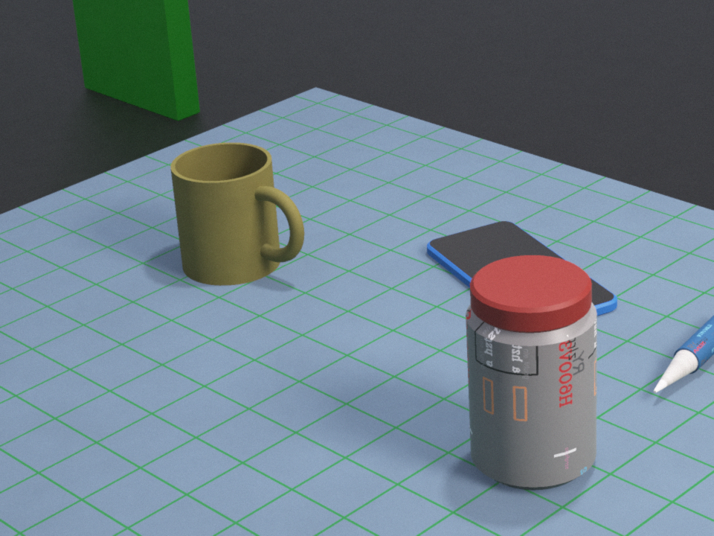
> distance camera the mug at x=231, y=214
1151 mm.
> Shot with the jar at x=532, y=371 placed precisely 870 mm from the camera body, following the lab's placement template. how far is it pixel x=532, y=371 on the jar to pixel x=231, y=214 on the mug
317 mm.
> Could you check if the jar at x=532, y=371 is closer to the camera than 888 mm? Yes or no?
Yes.
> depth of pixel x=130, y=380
1039 mm.
